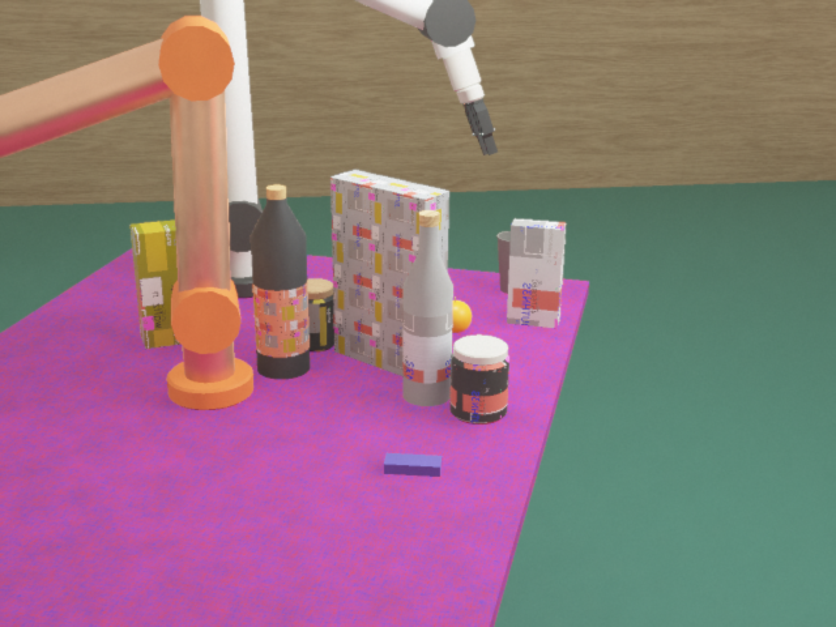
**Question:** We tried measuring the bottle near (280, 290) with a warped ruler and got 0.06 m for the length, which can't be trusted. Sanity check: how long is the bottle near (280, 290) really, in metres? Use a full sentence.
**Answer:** The true length of the bottle near (280, 290), not its pixel size, is 0.32 m.

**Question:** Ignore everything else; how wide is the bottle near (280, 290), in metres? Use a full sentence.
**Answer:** Width-wise, the bottle near (280, 290) comes in at 0.08 m.

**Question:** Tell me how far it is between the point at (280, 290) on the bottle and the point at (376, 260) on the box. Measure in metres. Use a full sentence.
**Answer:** A string stretched from the point at (280, 290) on the bottle to the point at (376, 260) on the box would measure 0.16 m.

